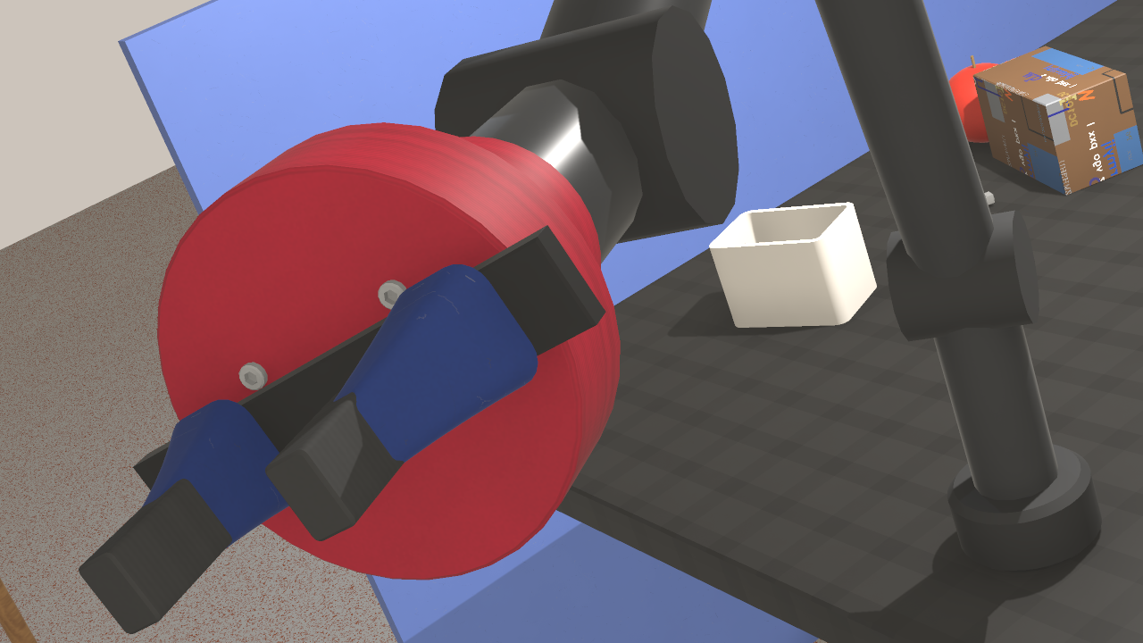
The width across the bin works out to 4.1 in.
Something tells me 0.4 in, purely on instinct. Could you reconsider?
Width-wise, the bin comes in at 4.1 in.
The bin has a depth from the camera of 41.7 in.
